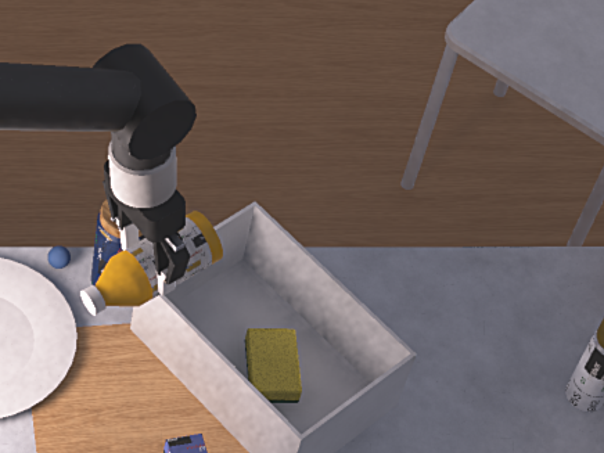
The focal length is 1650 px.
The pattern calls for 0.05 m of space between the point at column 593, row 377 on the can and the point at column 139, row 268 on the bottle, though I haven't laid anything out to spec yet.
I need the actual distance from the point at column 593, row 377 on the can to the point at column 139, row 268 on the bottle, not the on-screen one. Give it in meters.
0.67
